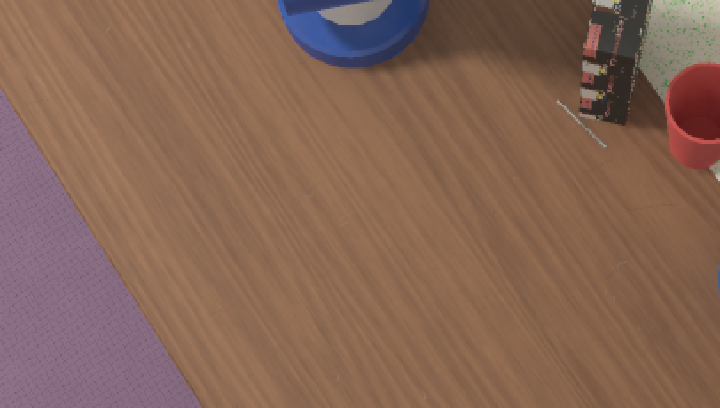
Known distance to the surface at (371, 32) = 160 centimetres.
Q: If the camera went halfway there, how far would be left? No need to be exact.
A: Going by the figure you gave, it's 80 centimetres.
